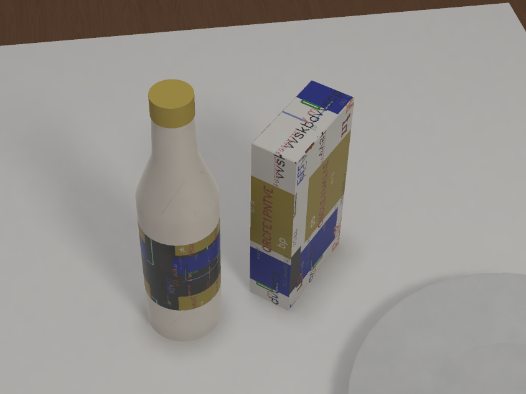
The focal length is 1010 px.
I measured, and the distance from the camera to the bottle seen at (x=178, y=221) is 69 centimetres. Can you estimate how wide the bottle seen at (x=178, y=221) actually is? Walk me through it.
Depth = 69.0 cm, as given
Edges: (137, 212), (219, 208)
Size in the image = sqrt((219 - 137)^2 + (212 - 208)^2) = 82 px
Physical size = depth * size in the image / focal length = 69.0 * 82 / 1010 = 5.6 cm
